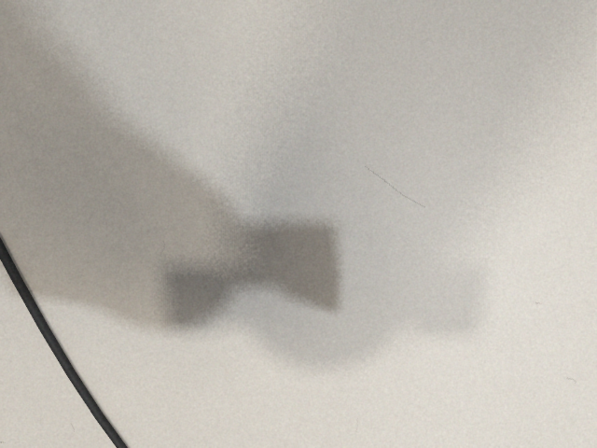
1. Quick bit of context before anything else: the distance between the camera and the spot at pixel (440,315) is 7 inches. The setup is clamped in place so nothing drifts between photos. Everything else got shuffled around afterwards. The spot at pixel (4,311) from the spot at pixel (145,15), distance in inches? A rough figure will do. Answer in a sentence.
The Euclidean distance from the spot at pixel (4,311) to the spot at pixel (145,15) measures 5 inches.
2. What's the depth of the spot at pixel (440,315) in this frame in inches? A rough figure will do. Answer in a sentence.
In camera coordinates, the spot at pixel (440,315) has a depth of 7 inches.
